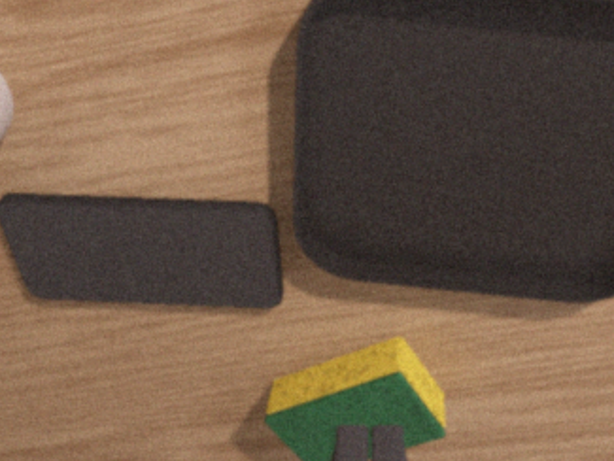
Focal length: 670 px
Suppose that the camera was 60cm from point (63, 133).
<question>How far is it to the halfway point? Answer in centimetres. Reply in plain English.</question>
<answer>It works out to 30 centimetres.</answer>
